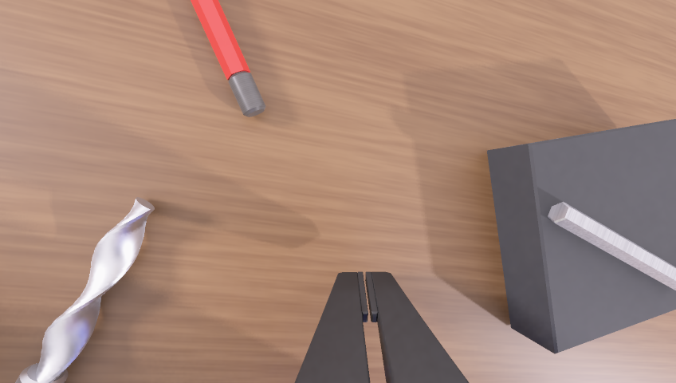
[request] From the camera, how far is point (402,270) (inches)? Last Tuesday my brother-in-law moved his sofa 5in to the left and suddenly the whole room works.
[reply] 5in
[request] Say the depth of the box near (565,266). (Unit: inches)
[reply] 4in
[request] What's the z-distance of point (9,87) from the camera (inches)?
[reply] 4in
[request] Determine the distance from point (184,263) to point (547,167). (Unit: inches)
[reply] 5in
